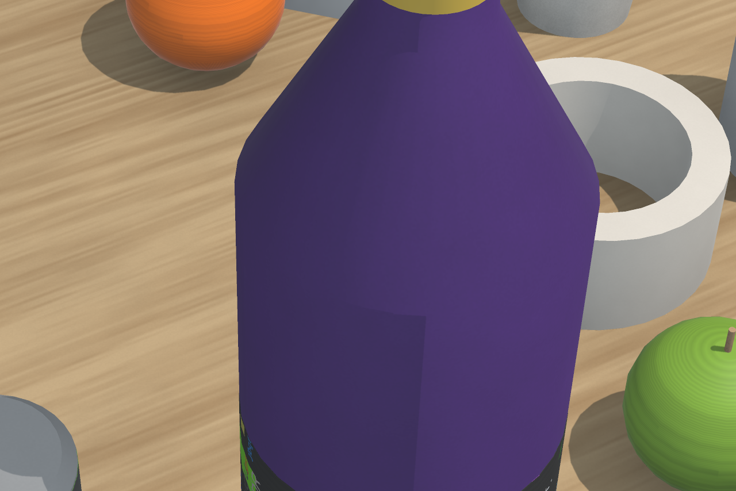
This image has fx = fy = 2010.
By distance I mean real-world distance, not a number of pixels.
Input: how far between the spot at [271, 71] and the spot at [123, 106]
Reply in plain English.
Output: Somewhere around 67 millimeters.
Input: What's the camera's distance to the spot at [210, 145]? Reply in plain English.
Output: It's about 837 millimeters away.
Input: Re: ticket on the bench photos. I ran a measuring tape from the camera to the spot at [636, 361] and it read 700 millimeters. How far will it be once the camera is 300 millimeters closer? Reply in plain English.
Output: Going by the figure you gave, it's 400 millimeters.
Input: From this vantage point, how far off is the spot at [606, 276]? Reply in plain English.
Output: The camera is 746 millimeters from the spot at [606, 276].
